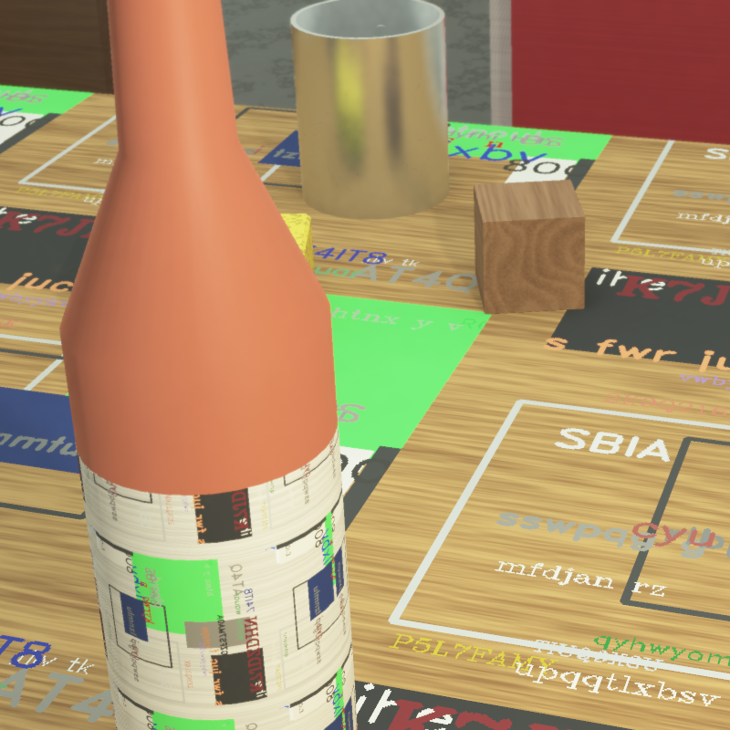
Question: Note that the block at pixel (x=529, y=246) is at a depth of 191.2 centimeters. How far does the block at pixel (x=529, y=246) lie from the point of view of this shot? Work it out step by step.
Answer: Depth = 191.2 cm (your figure)
No estimate is needed, so the answer is 191.2 cm.
